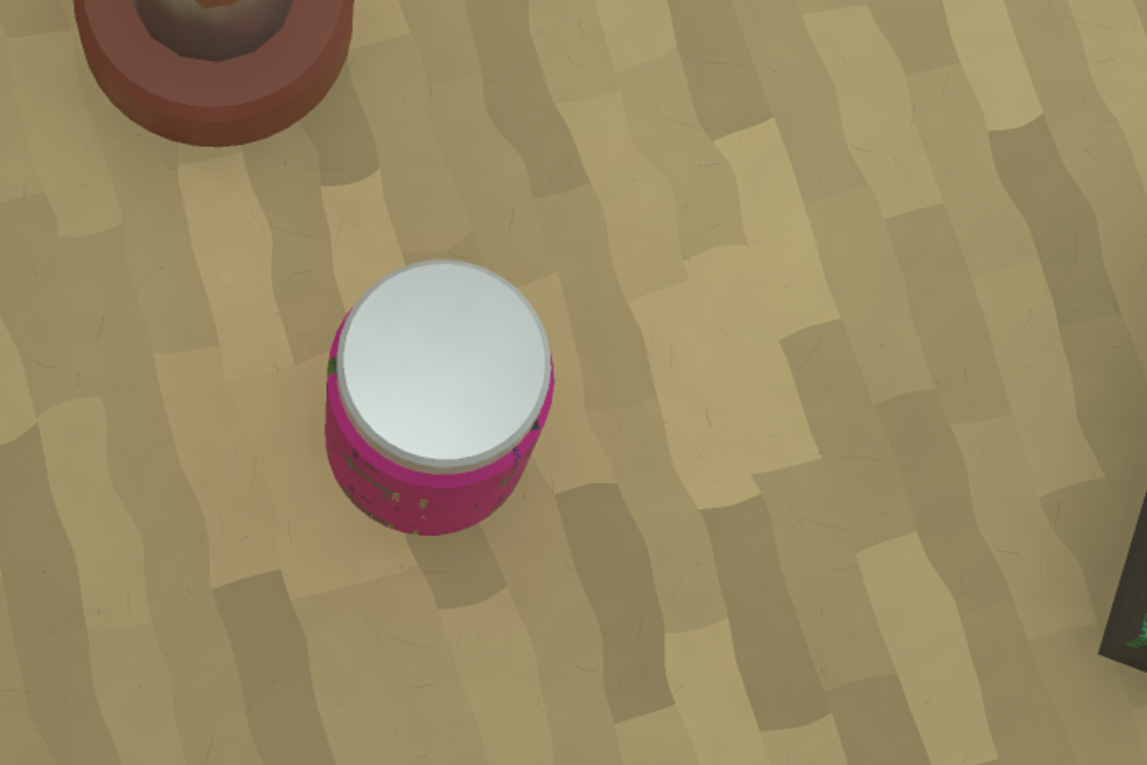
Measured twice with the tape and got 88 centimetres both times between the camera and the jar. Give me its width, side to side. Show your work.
Distance from the camera = 88.0 cm, as given
Endpoints: (327, 398), (551, 398)
Size in pixels = 551 - 327 = 224 px
Focal length ~ 2390 px
Physical size = distance from the camera * size in pixels / focal length = 88.0 * 224 / 2390 = 8.2 cm
